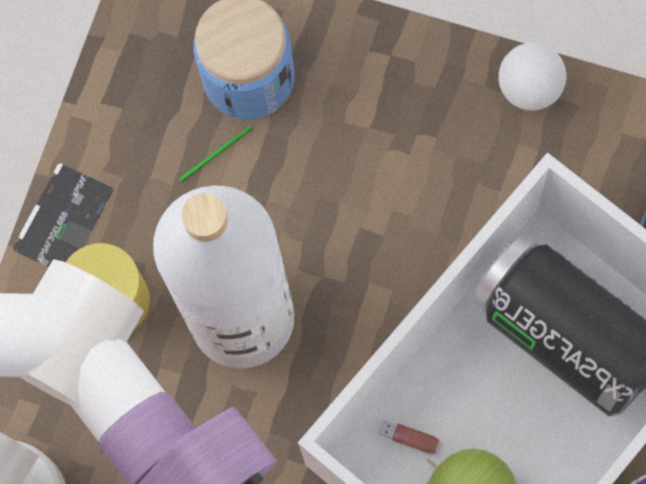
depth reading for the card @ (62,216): 154.2 cm.
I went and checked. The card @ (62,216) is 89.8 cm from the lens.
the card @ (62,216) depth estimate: 89.8 cm.
